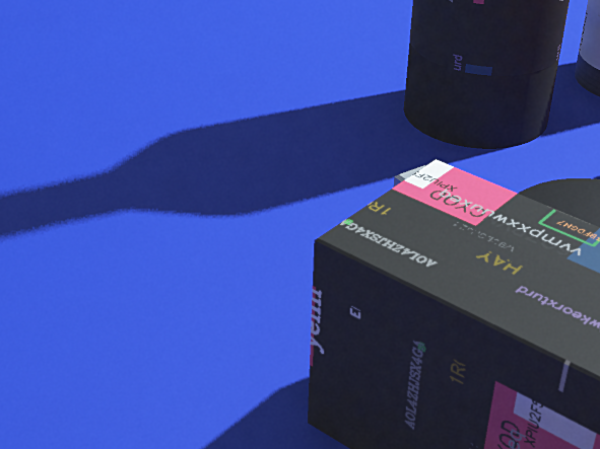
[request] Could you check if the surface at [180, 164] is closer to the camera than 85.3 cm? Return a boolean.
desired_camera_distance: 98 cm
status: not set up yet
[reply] true
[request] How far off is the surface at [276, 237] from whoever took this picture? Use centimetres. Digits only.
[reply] 44.8
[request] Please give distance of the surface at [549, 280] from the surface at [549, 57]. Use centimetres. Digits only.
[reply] 23.1
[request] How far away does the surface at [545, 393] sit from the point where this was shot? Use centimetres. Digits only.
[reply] 27.7
